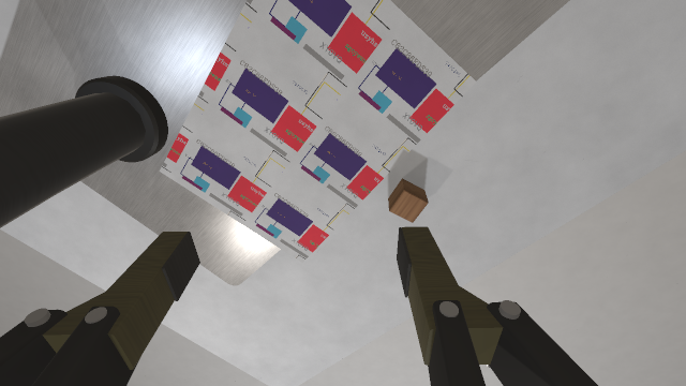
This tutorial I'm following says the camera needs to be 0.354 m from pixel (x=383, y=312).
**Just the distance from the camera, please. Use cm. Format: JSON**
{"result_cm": 45.2}

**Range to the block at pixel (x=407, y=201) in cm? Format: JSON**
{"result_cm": 32.8}

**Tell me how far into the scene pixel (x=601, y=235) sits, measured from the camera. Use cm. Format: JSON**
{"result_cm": 109.1}

